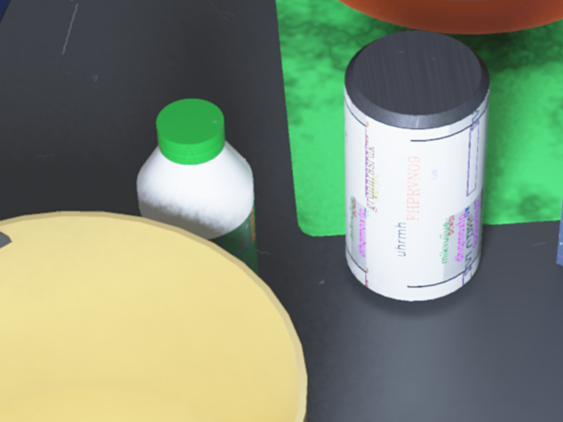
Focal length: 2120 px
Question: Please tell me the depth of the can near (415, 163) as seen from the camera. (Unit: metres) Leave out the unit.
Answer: 0.951

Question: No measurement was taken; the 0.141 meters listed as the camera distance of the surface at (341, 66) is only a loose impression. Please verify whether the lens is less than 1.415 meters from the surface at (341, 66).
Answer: Yes.

